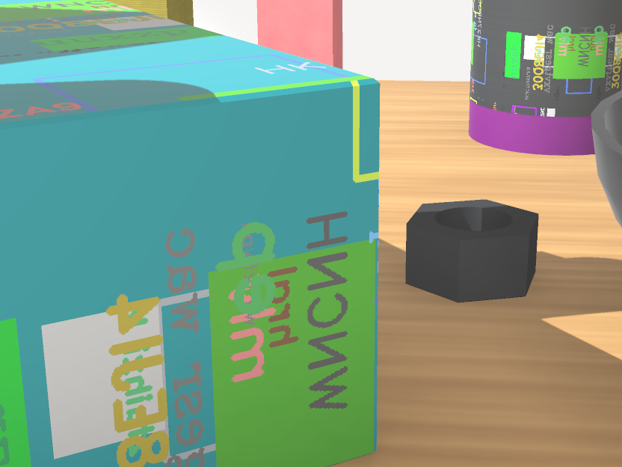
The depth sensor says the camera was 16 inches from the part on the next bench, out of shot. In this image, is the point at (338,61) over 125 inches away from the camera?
no
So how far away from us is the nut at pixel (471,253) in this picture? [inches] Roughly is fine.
11 inches
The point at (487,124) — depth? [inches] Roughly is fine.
17 inches
